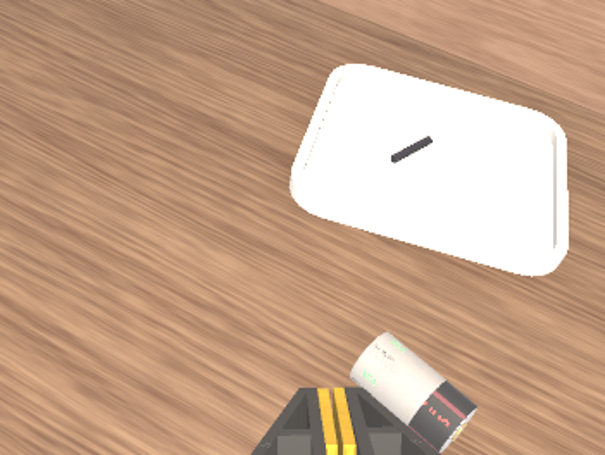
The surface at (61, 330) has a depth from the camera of 38.1 cm.
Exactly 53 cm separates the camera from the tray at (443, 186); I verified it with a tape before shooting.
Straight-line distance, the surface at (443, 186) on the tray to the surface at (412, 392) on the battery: 20.7 cm.
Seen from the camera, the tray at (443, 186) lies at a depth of 53 cm.
